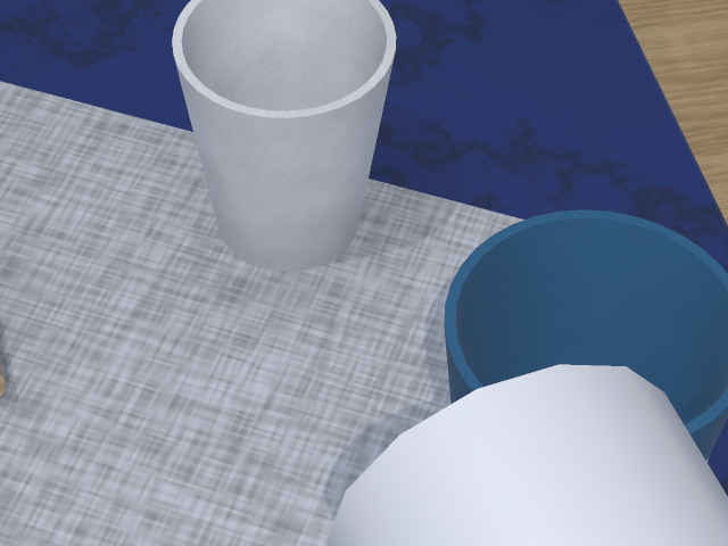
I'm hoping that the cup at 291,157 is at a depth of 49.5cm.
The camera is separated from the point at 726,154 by 181cm.
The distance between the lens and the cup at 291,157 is 58.3cm.
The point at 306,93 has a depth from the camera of 64.3cm.
